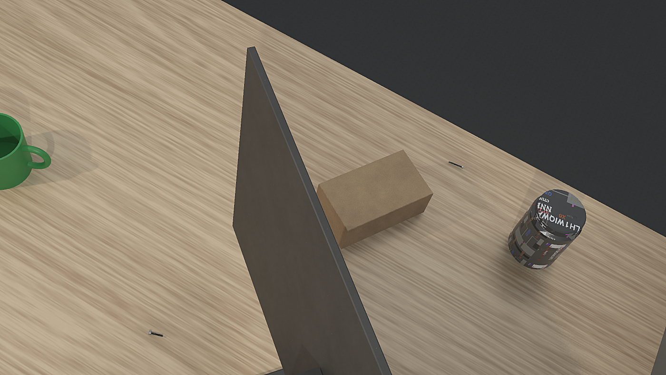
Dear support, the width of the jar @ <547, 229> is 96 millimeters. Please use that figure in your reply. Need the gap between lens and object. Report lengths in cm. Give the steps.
Actual size = 9.6 cm (given)
Opposite edges: (526, 211), (567, 247)
Size in pixels = √((567 - 526)² + (247 - 211)²) = 55 px
Focal length ≈ 760 px
Distance from the camera = focal length × actual size / size in pixels = 760 × 9.6 / 55 = 132.7 cm
